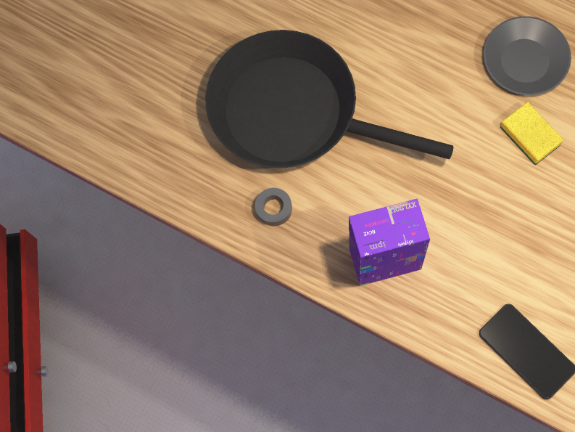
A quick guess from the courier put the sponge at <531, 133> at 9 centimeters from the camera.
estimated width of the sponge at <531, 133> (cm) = 6
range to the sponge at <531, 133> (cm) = 137
